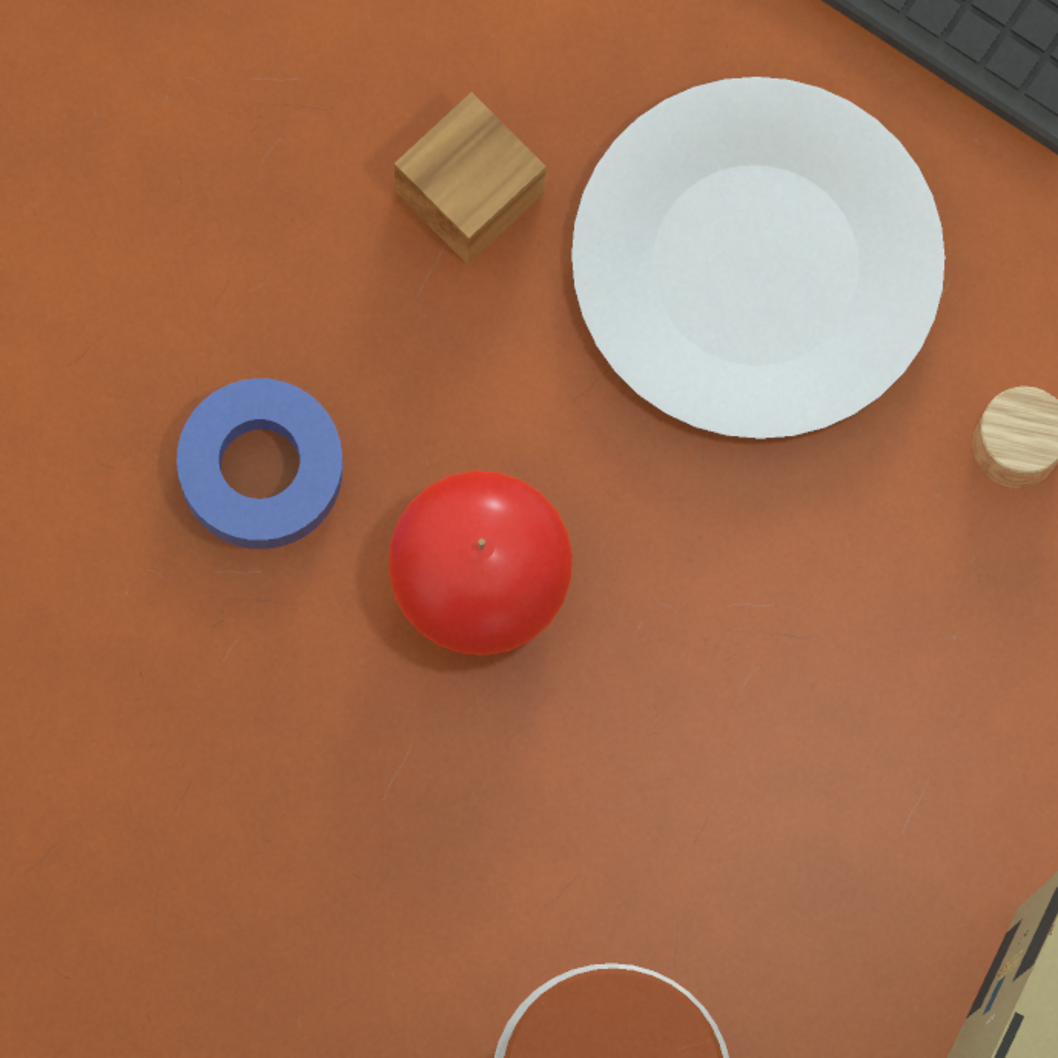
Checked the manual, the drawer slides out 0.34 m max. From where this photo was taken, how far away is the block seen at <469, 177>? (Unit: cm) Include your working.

True span ≈ 5.0 cm
Endpoints: (425, 133), (514, 222)
Span in pixels = √((514 - 425)² + (222 - 133)²) = 126 px
Focal length ≈ 4730 px
Distance from the camera = focal length · true span / span in pixels = 4730 · 5.0 / 126 = 187.7 cm
